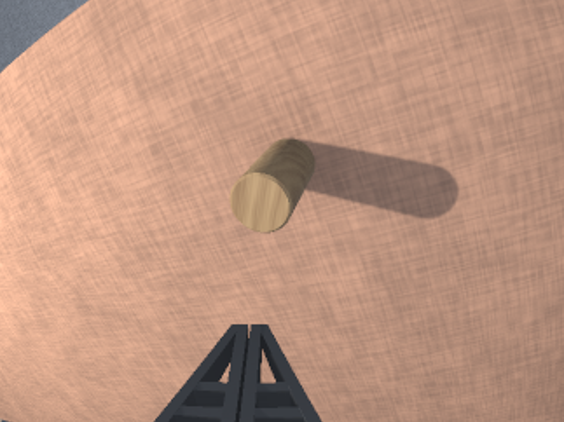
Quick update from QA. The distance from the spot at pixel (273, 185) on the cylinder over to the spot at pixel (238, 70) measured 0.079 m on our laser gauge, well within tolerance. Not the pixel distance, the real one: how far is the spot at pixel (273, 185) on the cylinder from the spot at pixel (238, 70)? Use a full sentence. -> From the spot at pixel (273, 185) on the cylinder to the spot at pixel (238, 70) it is 0.079 m.
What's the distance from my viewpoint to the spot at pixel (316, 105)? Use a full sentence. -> Measured from the camera, the spot at pixel (316, 105) is 0.208 m away.
